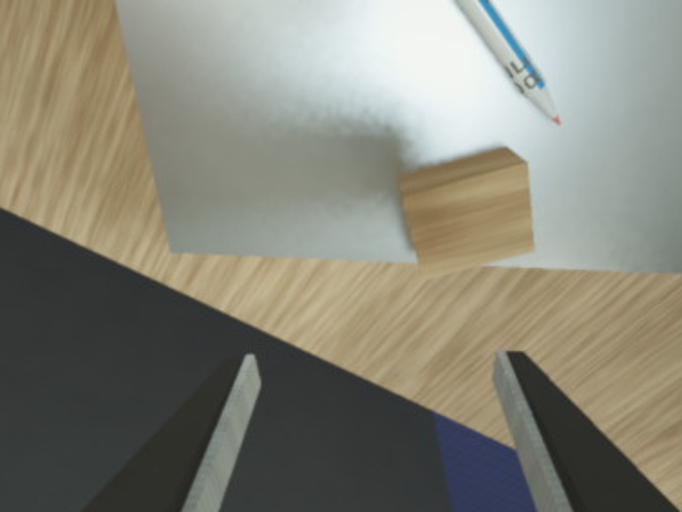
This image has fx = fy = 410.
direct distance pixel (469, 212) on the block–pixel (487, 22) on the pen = 6.2 cm
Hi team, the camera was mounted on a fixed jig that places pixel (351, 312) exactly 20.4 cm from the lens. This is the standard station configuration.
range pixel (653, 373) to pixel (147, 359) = 57.9 cm
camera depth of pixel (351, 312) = 20.4 cm
